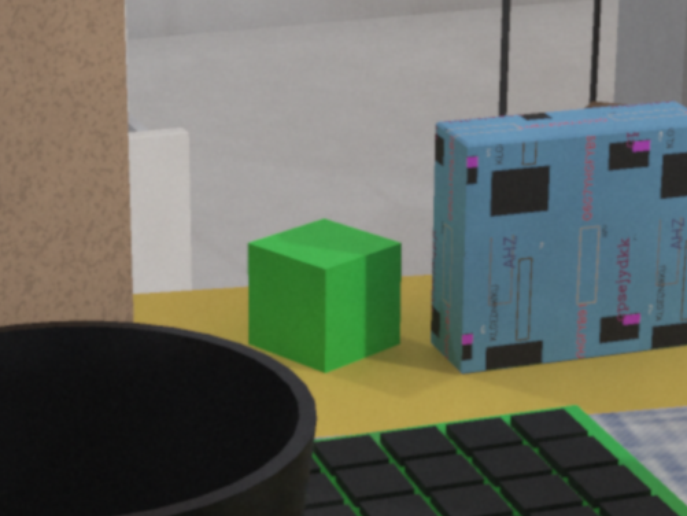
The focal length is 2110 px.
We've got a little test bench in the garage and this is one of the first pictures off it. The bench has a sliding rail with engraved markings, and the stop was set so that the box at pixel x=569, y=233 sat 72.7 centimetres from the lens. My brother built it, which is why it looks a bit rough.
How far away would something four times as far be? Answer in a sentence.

Going by the figure you gave, it's 290.8 centimetres.

